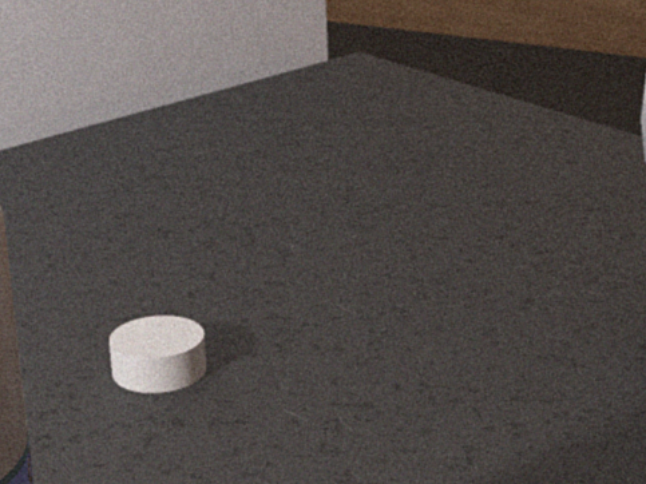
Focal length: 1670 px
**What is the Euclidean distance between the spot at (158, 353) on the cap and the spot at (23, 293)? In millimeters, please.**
165

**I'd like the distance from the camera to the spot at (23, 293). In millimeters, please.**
1031

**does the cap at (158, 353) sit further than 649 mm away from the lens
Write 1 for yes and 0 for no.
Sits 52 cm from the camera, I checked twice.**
0

